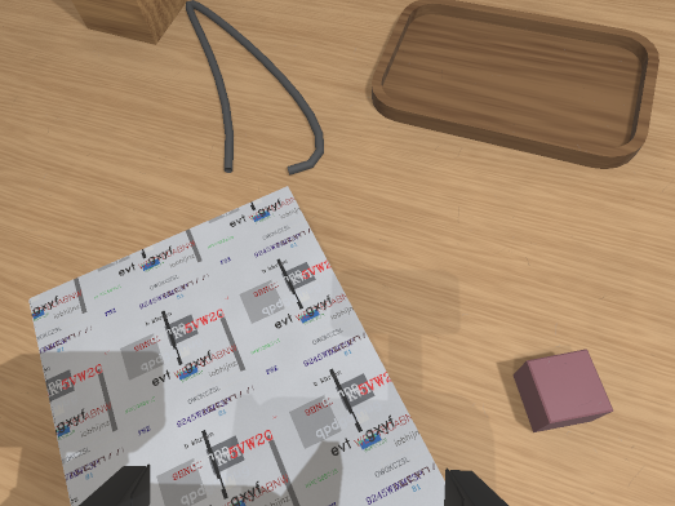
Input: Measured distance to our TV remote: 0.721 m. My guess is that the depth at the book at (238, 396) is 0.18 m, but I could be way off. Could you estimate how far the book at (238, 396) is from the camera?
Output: 0.253 m or so.
